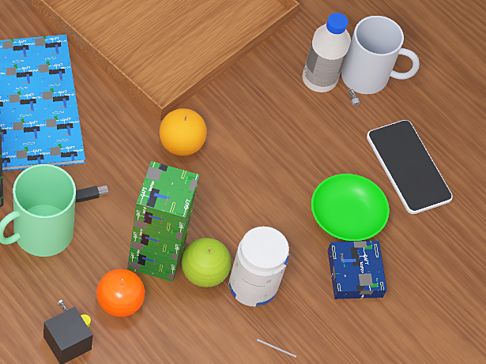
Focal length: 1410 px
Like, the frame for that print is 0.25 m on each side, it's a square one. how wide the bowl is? 0.11 m
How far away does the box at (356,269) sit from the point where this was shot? 2.06 m
